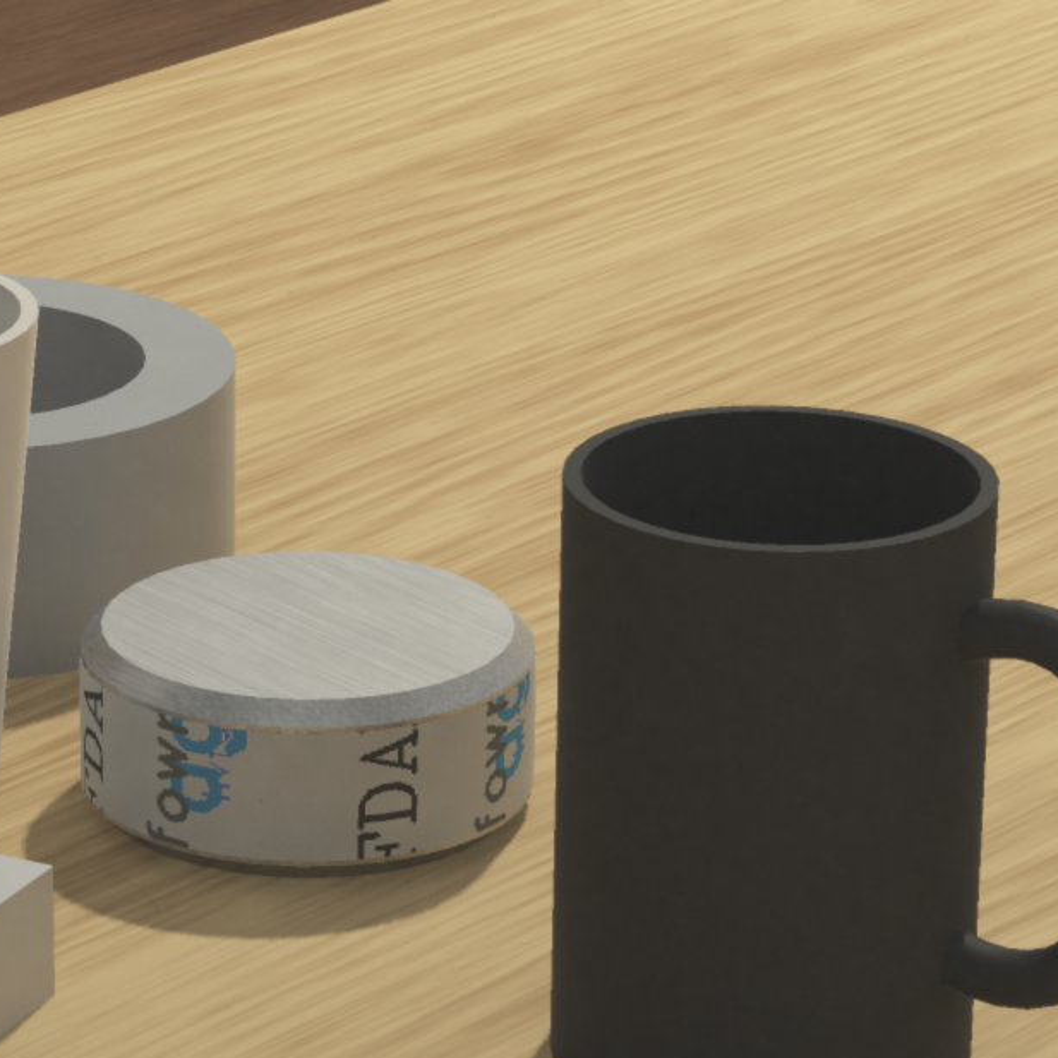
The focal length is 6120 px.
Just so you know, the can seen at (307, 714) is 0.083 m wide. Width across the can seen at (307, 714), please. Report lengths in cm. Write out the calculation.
Actual size ≈ 8.3 cm (your figure)
No estimate is needed, so the answer is 8.3 cm.
